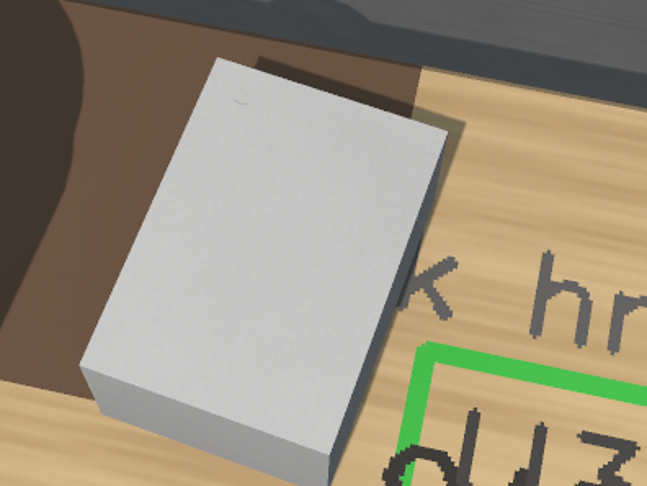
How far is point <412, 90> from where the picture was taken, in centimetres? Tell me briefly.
It's 26.3 centimeters away.
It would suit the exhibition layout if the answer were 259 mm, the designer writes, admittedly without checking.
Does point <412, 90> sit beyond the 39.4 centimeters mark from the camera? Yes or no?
No
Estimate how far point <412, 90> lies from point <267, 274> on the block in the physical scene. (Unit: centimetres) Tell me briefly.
~6 centimeters
